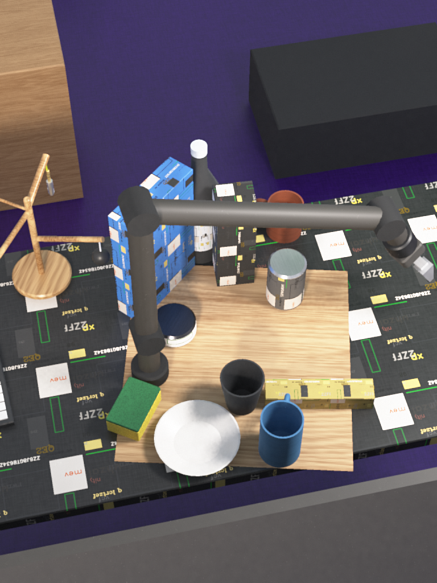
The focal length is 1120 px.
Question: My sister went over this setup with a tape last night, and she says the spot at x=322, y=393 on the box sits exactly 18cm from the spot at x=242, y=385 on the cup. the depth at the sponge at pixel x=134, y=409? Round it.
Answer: About 242cm.

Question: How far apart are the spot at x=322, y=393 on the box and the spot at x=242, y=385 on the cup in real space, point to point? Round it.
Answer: 18cm.

